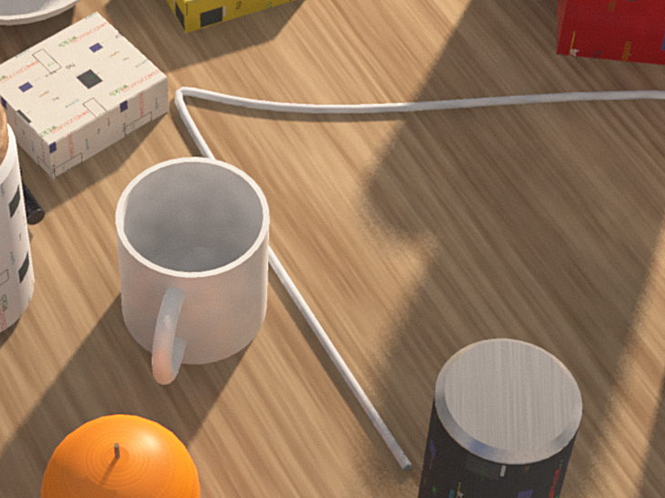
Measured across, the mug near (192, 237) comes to 3 inches.
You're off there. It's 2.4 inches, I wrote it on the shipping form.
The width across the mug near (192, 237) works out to 2.4 inches.
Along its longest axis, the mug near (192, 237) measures 3.5 inches.
